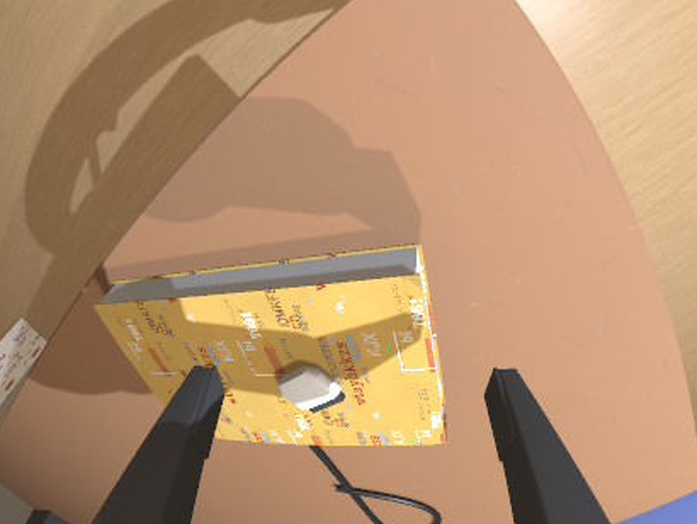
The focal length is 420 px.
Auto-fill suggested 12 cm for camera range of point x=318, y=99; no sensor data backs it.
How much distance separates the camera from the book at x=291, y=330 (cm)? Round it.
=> roughly 20 cm
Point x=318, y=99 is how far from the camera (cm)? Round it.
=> roughly 16 cm
